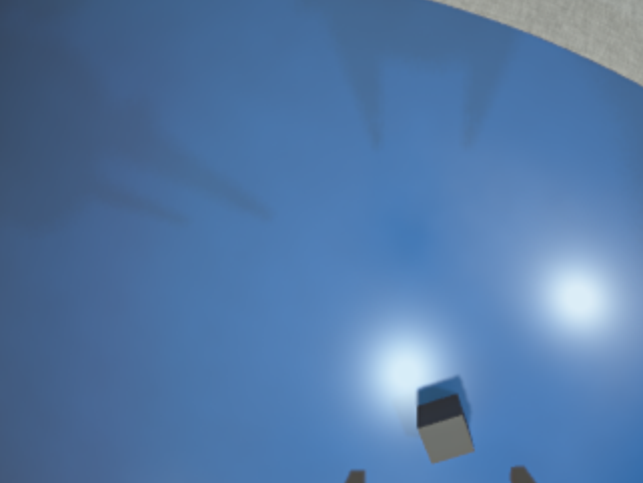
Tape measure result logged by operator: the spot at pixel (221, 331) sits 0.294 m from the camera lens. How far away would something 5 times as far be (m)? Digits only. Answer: 1.47
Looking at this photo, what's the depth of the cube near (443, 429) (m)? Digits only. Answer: 0.246
